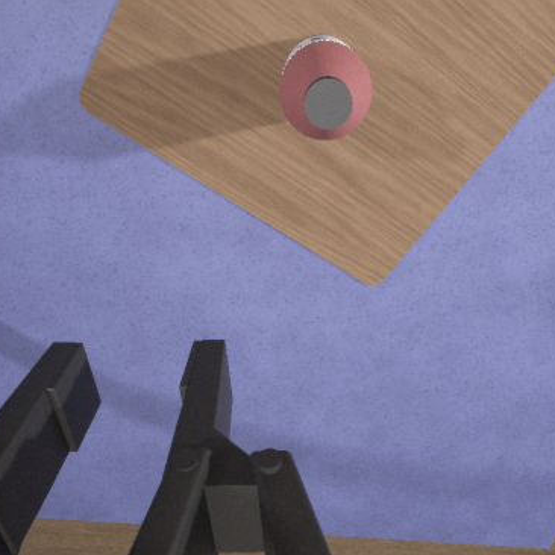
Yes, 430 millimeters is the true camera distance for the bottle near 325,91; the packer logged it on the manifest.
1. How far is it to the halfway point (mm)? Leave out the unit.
215
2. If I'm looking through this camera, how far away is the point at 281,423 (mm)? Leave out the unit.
896
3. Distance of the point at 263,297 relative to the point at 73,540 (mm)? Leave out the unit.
2945
